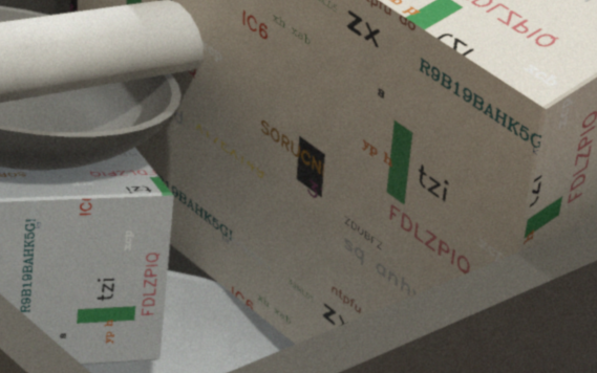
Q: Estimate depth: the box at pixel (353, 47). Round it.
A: The box at pixel (353, 47) sits about 64 cm away.
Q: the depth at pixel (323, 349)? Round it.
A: 54 cm, roughly.
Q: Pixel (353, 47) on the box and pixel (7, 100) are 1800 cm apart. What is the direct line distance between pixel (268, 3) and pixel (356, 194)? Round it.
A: Just about 7 cm.
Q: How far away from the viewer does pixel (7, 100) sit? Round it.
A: Looks like 65 cm.
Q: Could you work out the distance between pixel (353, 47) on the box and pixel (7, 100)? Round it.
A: Roughly 11 cm. The 1800 cm figure must have the wrong number or unit.
